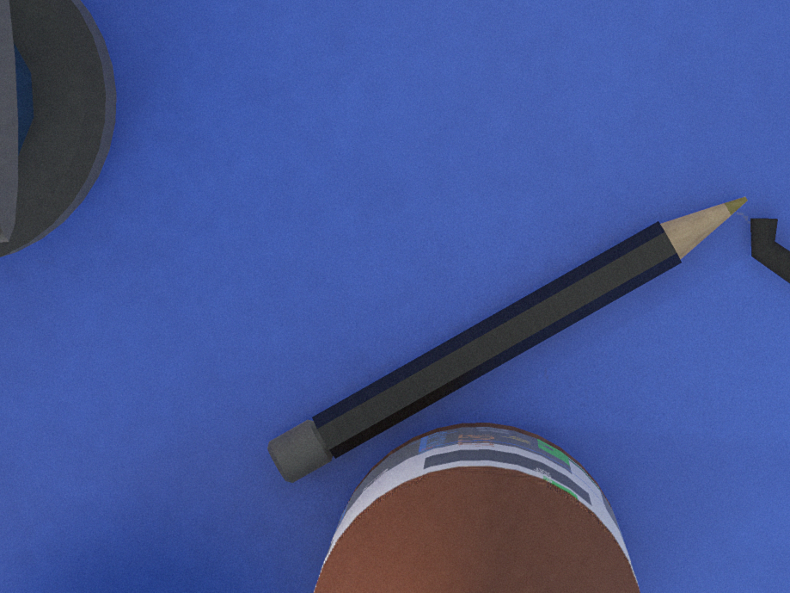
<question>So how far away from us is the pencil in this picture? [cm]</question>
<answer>approx. 95.8cm</answer>
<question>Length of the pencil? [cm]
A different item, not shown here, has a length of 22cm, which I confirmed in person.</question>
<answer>approx. 11.5cm</answer>
